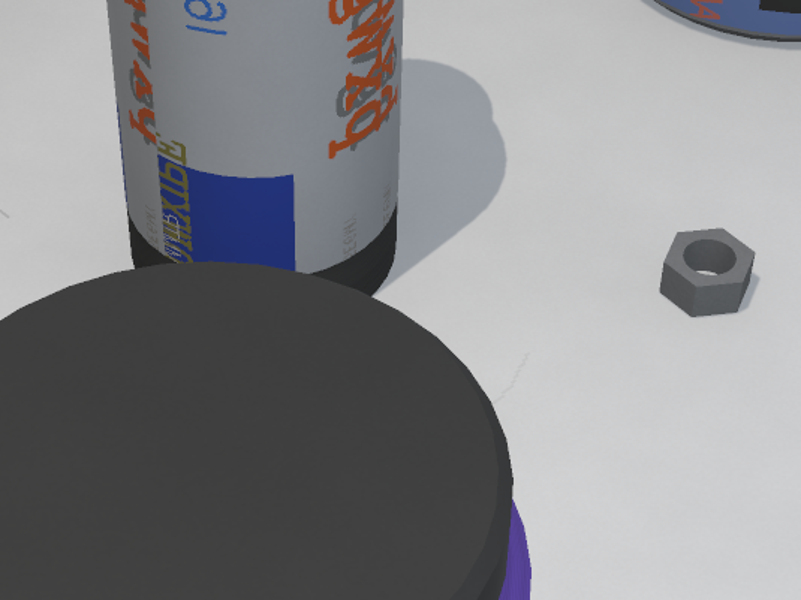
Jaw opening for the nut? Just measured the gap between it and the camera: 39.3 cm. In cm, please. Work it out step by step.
Depth ≈ 39.3 cm, as given
Edges: (663, 263), (748, 280)
Size in the image = √((748 − 663)² + (280 − 263)²) = 87 px
Focal length ≈ 2210 px
True size = depth × size in the image / focal length = 39.3 × 87 / 2210 = 1.5 cm
